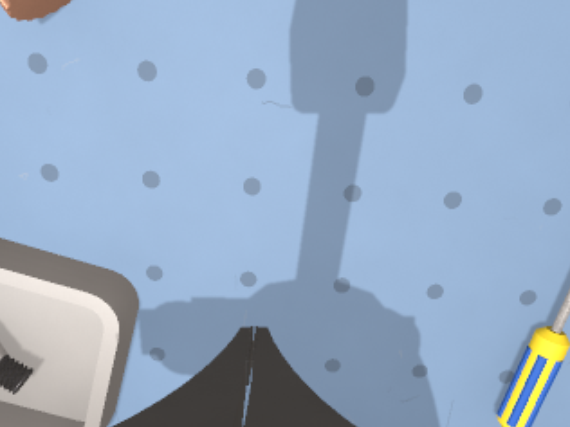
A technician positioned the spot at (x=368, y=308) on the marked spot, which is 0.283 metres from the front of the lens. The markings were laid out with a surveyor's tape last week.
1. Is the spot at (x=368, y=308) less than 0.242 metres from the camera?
no
